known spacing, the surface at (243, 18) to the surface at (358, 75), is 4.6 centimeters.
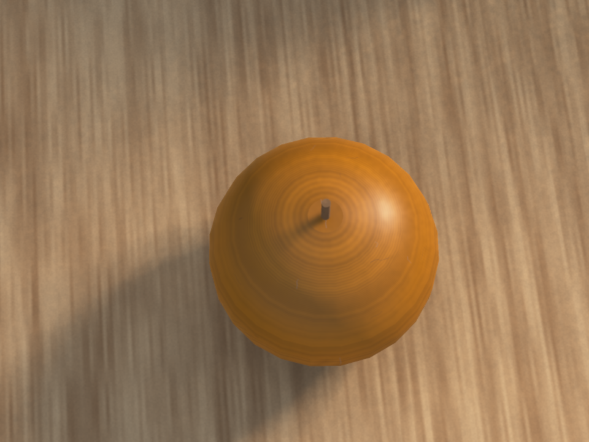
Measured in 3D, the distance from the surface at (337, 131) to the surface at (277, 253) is 9.1 centimeters.
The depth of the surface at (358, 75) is 45.5 centimeters.
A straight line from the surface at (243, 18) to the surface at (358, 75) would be 4.6 centimeters long.
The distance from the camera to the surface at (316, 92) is 45.3 centimeters.
